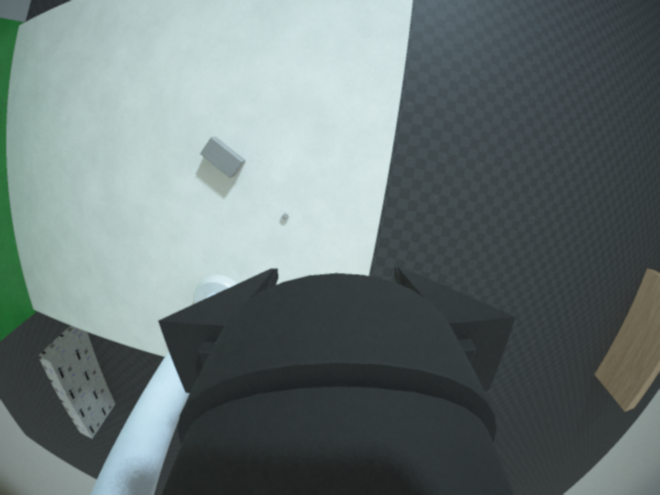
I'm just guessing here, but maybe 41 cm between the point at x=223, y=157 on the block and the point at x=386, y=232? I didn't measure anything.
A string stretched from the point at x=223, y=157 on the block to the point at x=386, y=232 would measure 89 cm.
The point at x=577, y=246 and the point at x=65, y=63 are 199 cm apart.
